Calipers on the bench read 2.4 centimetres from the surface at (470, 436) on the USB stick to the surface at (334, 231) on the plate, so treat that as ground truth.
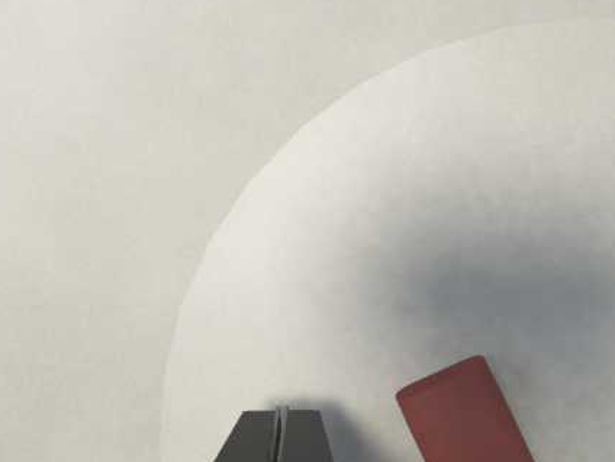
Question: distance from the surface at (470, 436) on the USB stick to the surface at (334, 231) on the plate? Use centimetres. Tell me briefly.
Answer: Straight line: 2.4 centimetres.

